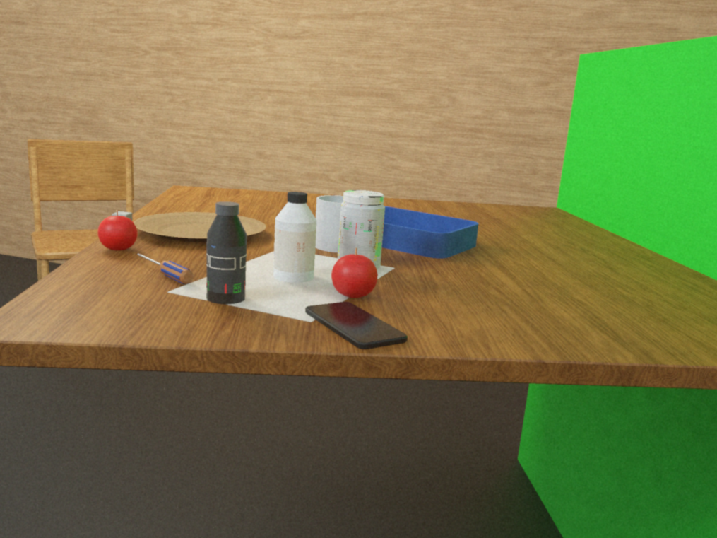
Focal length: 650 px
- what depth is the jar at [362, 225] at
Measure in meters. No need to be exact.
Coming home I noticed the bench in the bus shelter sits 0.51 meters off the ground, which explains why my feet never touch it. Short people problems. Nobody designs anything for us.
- Roughly 1.03 meters from the viewpoint.
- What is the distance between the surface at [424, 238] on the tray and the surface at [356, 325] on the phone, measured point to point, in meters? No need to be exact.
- 0.44 meters or so.
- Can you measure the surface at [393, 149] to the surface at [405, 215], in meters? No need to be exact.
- 1.9 meters
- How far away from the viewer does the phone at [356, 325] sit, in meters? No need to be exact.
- About 0.79 meters.
